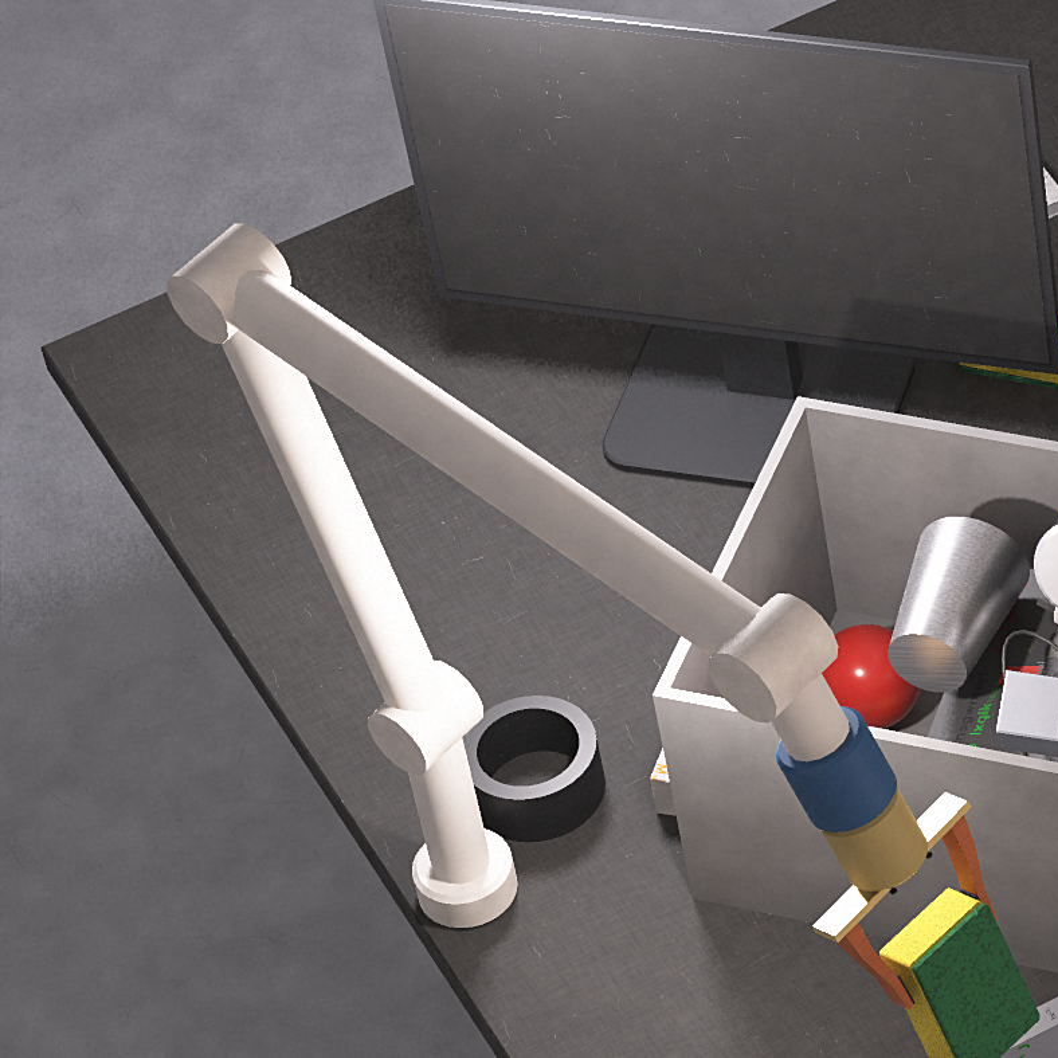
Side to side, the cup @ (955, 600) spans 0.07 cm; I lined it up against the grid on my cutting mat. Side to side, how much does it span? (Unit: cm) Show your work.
0.07 cm can't be right, so I'll go by the picture.
Distance: about 377.3 cm
Edges: (909, 578), (995, 630)
Apparent size = sqrt((995 - 909)^2 + (630 - 578)^2) = 100 px
Focal length: about 5320 px
True size = distance * apparent size / focal length = 377.3 * 100 / 5320 = 7.1 cm
